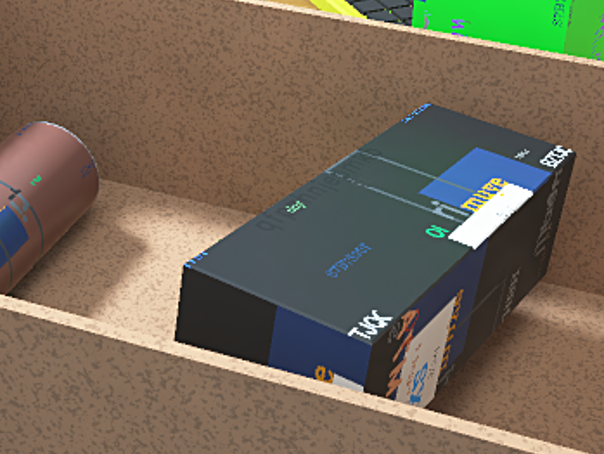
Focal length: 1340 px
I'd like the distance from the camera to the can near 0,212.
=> 59.2 cm
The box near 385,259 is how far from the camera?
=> 46.9 cm
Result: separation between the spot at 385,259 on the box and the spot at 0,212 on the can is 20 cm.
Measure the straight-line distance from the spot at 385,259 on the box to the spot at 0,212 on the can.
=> 20 cm
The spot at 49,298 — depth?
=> 60.5 cm
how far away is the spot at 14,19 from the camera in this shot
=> 66.1 cm
